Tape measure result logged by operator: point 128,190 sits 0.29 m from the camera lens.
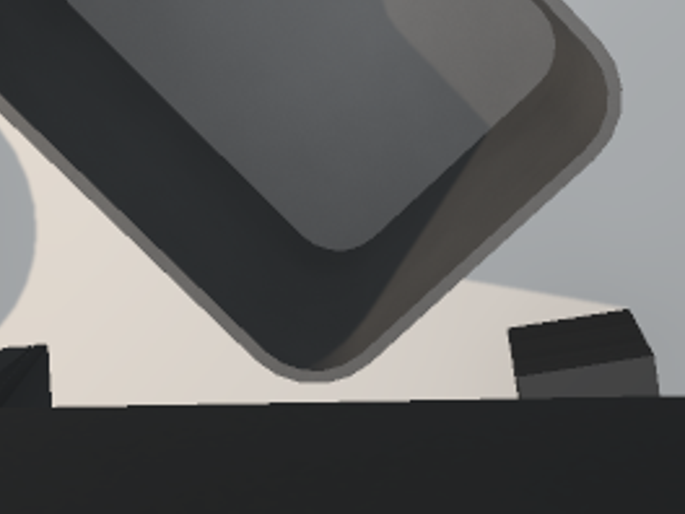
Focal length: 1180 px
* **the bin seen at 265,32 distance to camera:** 0.36 m
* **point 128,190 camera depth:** 0.29 m
